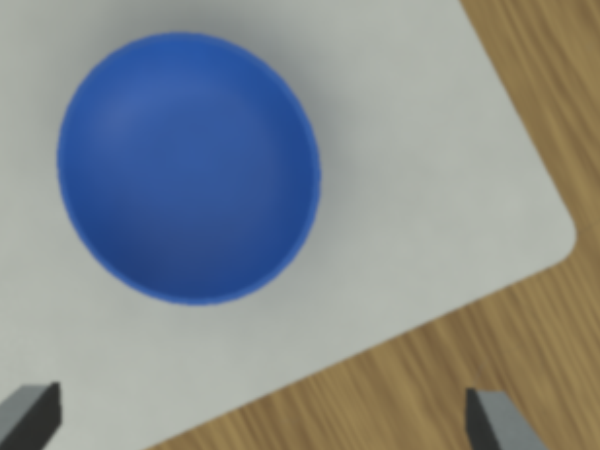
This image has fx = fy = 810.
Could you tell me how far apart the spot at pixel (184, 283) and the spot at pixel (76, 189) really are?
Approximately 60 mm

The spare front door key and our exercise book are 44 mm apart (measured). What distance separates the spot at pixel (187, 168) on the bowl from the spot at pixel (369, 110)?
Approximately 82 mm

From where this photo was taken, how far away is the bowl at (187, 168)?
Approximately 350 mm

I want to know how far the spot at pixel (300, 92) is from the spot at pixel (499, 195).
Approximately 93 mm

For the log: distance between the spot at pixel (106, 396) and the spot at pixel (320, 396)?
Approximately 104 mm

